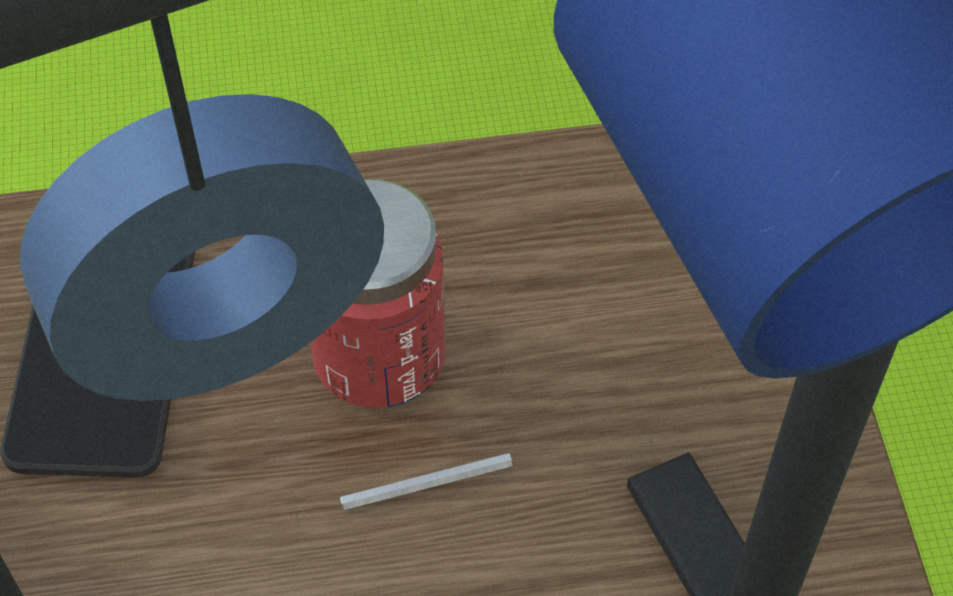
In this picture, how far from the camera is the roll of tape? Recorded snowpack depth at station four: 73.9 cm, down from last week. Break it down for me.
True span ≈ 6.9 cm
Endpoints: (39, 321), (358, 171)
Span in pixels = √((358 - 39)² + (321 - 171)²) = 353 px
Focal length ≈ 1660 px
Distance from the camera = focal length × true span / span in pixels = 1660 × 6.9 / 353 = 32.4 cm
